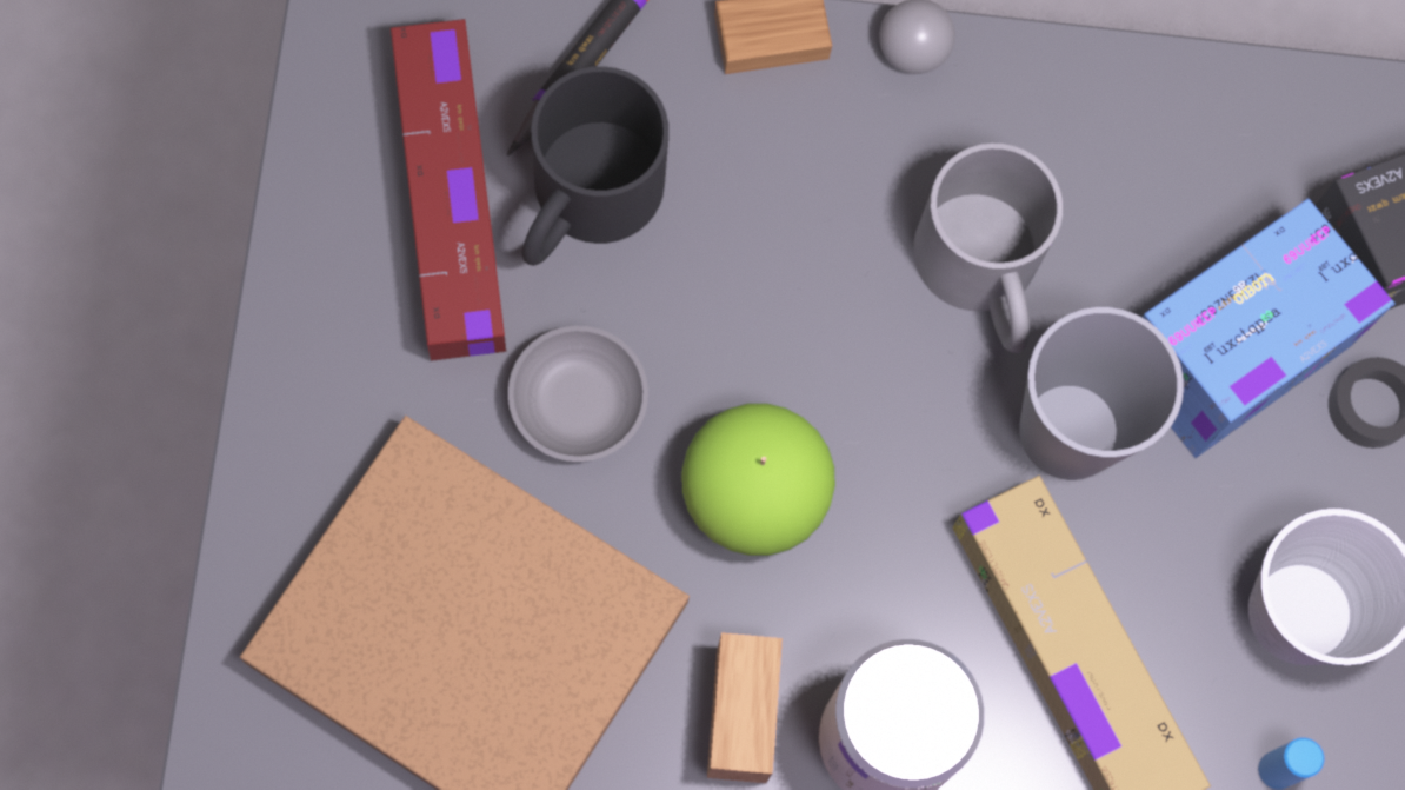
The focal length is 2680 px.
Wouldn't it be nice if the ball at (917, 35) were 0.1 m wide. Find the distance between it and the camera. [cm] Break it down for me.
Actual size ≈ 4.2 cm
Endpoints: (890, 63), (943, 10)
Size in pixels = √((943 − 890)² + (63 − 10)²) = 75 px
Distance from the camera = focal length × actual size ÷ size in pixels = 2680 × 4.2 ÷ 75 = 150.1 cm
